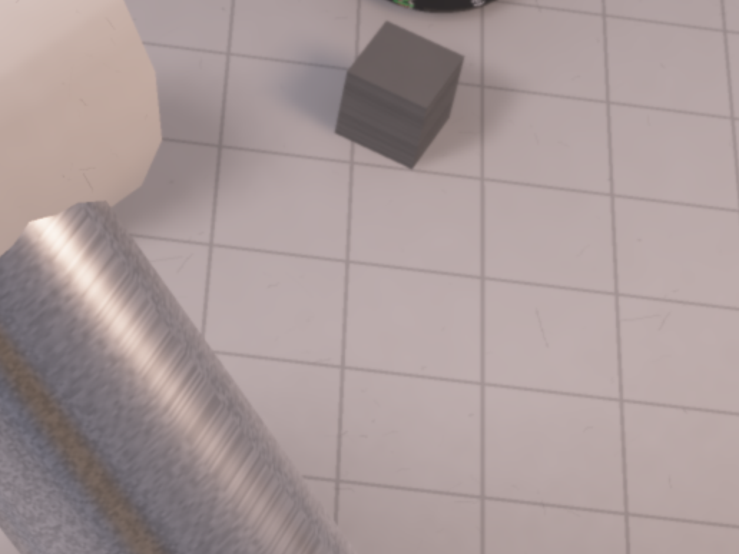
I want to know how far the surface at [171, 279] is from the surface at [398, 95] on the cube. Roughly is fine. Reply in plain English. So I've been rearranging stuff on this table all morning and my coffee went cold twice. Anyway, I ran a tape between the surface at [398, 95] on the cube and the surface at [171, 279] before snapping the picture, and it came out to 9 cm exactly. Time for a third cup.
You said it's 9 cm.
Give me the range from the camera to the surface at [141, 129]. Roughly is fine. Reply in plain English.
Depth: 49 cm.
